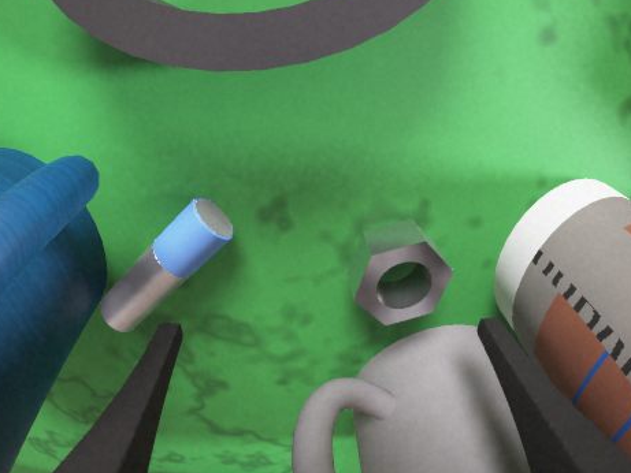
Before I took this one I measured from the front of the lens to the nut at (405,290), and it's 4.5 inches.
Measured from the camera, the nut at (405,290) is 4.5 inches away.
